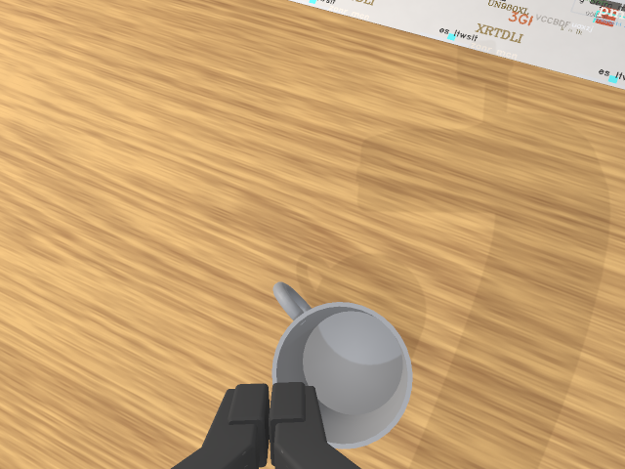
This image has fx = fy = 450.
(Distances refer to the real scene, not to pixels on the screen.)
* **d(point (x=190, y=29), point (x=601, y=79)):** 1038 millimetres.
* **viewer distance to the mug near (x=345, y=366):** 382 millimetres.
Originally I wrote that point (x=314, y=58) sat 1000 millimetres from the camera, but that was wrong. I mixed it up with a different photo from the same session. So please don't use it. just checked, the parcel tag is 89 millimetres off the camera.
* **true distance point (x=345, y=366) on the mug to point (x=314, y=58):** 297 millimetres.
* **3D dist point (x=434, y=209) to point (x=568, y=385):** 176 millimetres.
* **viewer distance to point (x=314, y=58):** 449 millimetres.
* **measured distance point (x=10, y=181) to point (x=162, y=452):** 324 millimetres.
